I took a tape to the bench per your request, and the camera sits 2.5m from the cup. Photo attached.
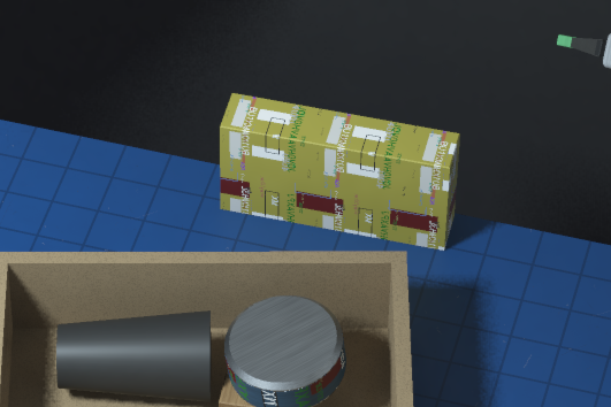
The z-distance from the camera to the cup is 2.5m.
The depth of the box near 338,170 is 2.61m.
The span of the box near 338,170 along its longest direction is 0.19m.
